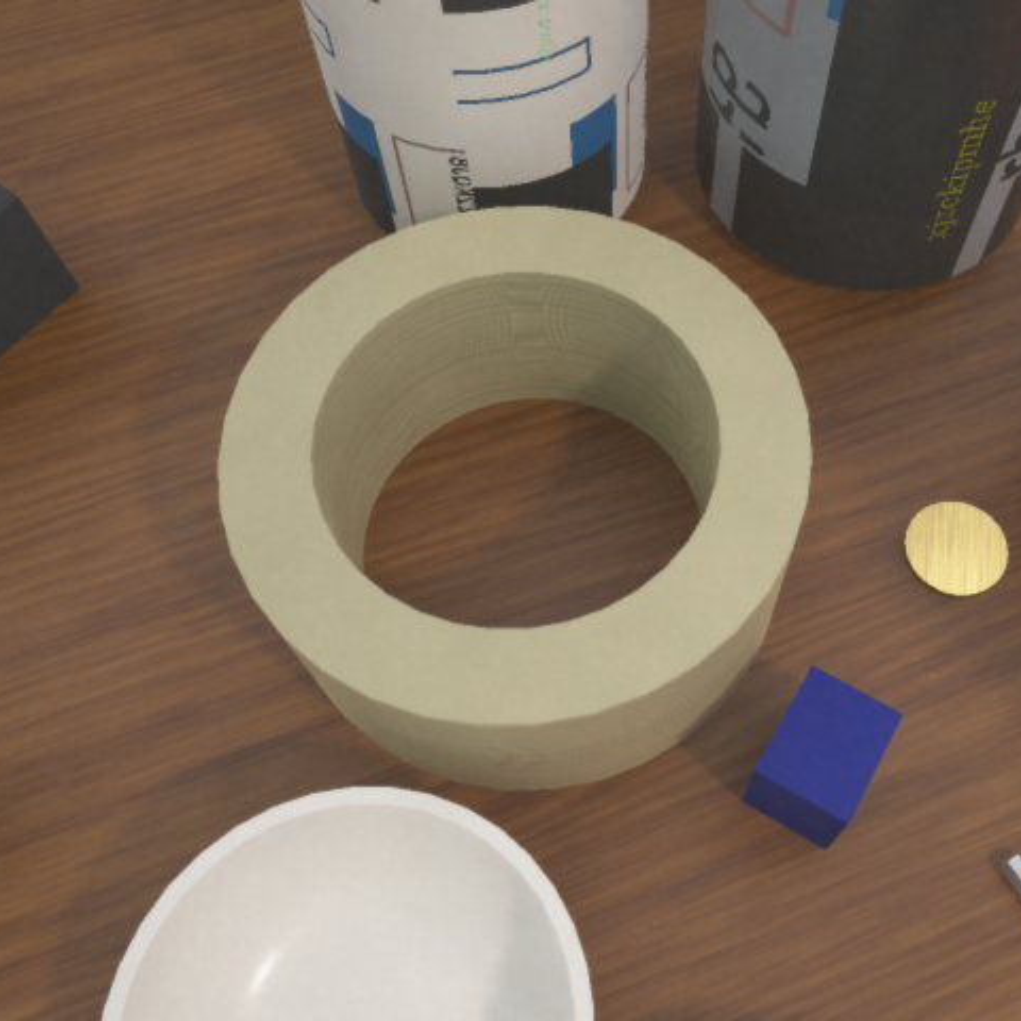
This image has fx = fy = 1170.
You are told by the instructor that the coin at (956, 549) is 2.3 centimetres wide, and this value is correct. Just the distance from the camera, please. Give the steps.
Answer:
True size = 2.3 cm (your figure)
Endpoints: (905, 549), (1007, 549)
Size in pixels = 1007 - 905 = 102 px
Distance from the camera = focal length * true size / size in pixels = 1170 * 2.3 / 102 = 26.4 cm
